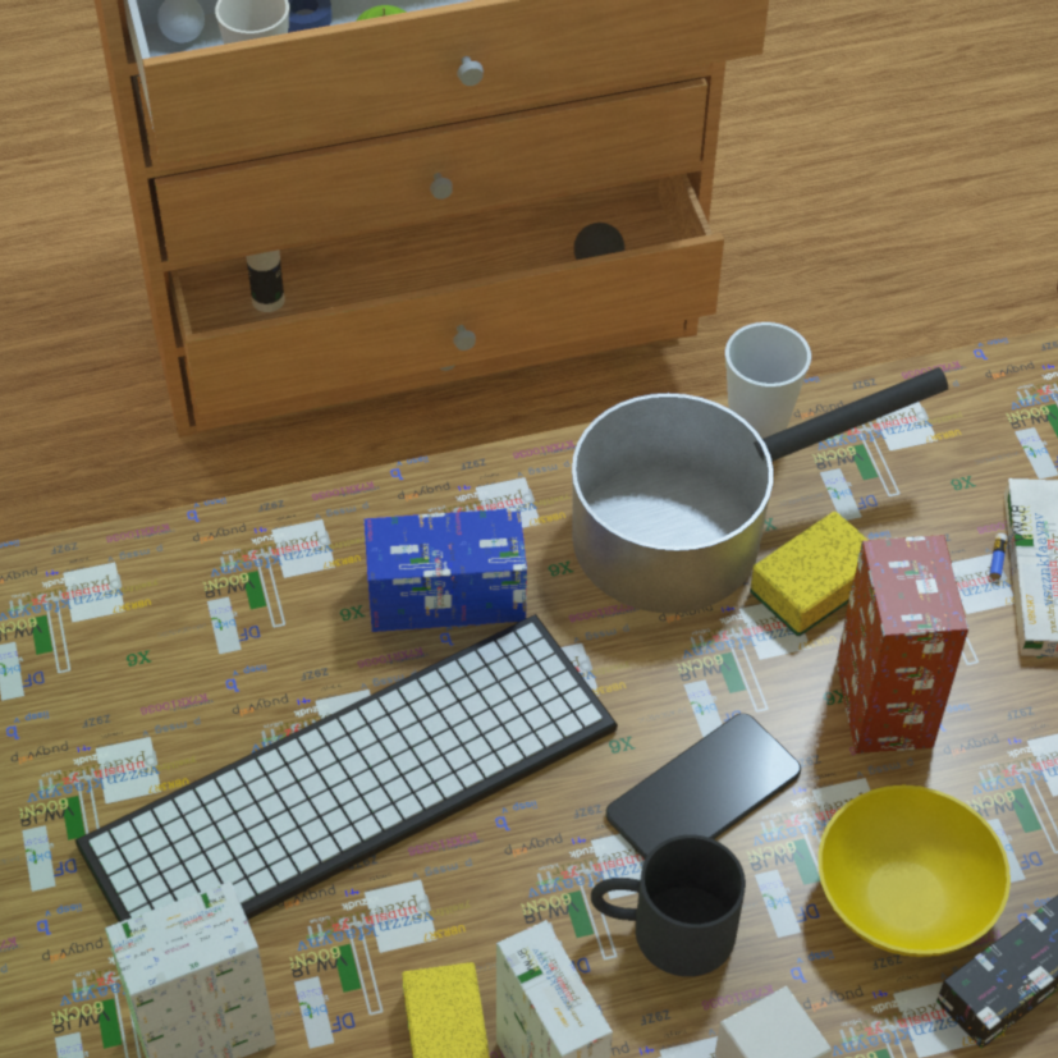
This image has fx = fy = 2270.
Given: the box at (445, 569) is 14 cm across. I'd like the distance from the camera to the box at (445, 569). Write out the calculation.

Physical span = 14.0 cm (given)
Endpoints: (367, 575), (527, 564)
Span in the image = sqrt((527 - 367)**2 + (575 - 564)**2) = 160 px
Depth = focal length * physical span / span in the image = 2270 * 14.0 / 160 = 198.6 cm
